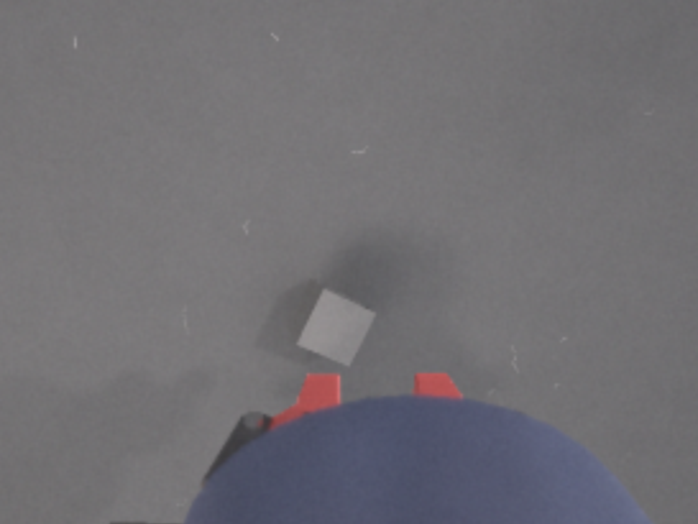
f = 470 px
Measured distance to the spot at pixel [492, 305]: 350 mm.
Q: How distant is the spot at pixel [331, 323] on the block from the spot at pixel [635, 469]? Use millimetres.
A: 336 mm
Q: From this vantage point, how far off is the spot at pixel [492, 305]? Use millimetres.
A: 350 mm
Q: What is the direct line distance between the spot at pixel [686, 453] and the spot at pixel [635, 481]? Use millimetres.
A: 57 mm
